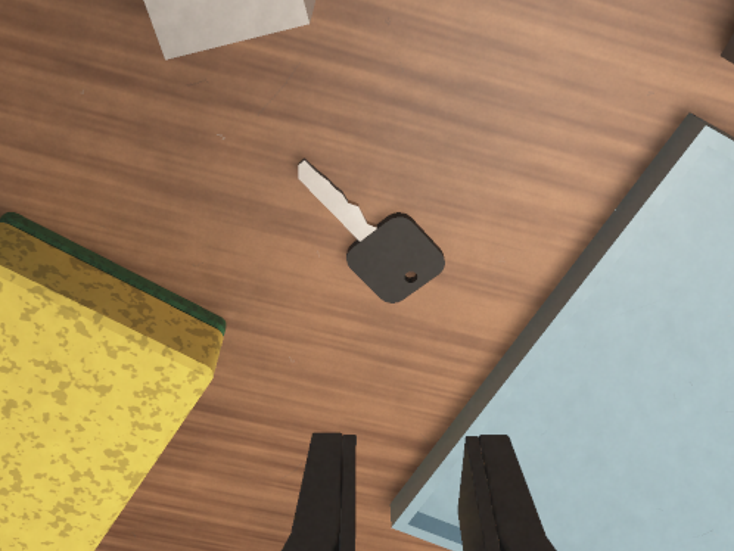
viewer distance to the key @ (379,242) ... 22 cm
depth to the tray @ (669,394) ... 25 cm
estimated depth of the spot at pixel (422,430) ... 27 cm
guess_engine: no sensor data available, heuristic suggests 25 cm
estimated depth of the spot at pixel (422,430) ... 27 cm
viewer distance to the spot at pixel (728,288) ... 23 cm
